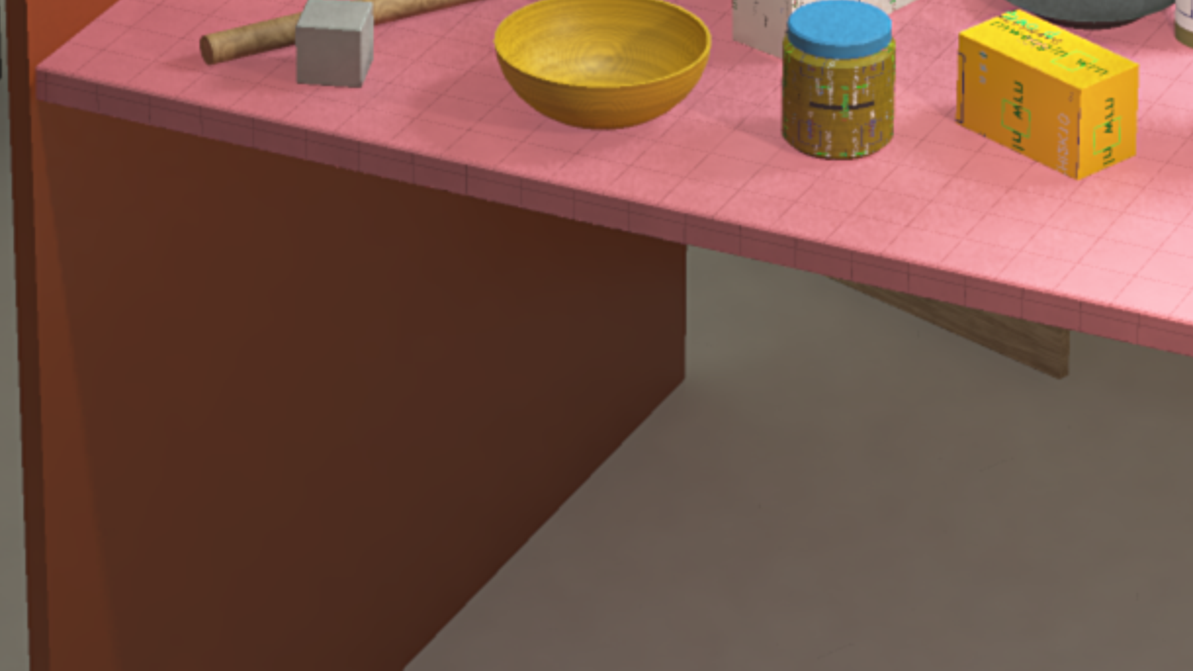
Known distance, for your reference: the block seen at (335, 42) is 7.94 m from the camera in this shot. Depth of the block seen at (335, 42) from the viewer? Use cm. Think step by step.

Depth = 794.0 cm (given)
There's nothing to calculate: the depth is 794.0 cm.
